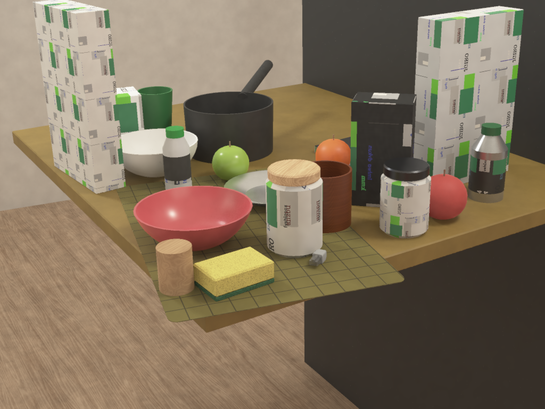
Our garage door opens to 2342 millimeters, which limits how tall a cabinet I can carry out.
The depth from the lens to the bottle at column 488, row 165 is 1209 millimeters.
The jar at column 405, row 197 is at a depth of 1085 millimeters.
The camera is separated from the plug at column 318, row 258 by 1036 millimeters.
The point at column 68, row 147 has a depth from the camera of 1357 millimeters.
